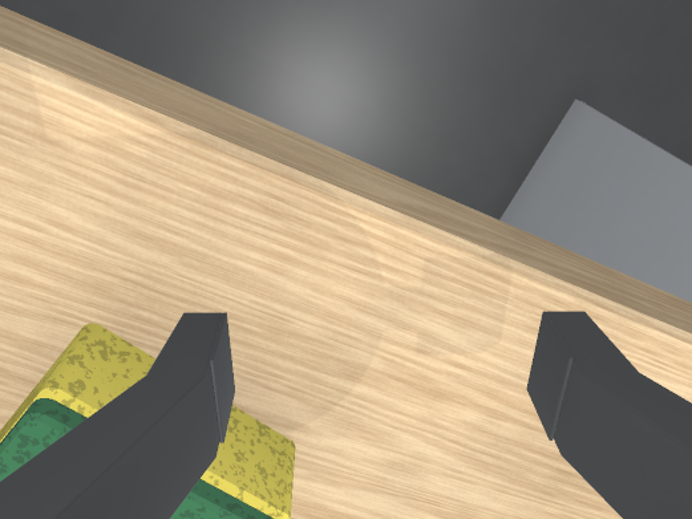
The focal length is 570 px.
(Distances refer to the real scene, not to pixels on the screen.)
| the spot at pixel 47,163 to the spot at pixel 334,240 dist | 6 cm. |
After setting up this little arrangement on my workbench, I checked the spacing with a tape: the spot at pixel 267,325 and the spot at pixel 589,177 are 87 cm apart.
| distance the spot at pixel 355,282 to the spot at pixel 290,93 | 93 cm. |
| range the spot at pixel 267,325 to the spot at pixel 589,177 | 87 cm. |
